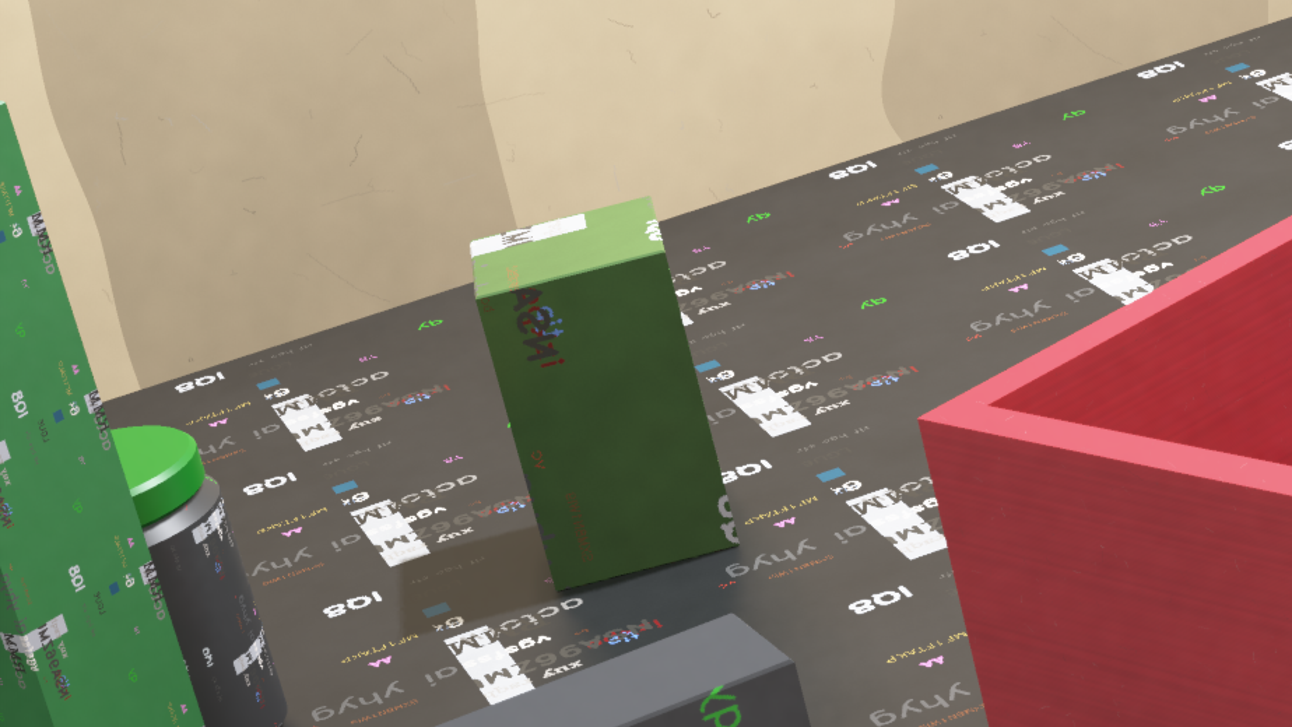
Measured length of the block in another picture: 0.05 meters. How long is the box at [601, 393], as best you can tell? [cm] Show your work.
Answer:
Depth ≈ 151.1 cm
Edges: (556, 220), (645, 570)
Size in pixels = sqrt((645 - 556)^2 + (570 - 220)^2) = 361 px
Focal length ≈ 4010 px
True size = depth * size in pixels / focal length = 151.1 * 361 / 4010 = 13.6 cm
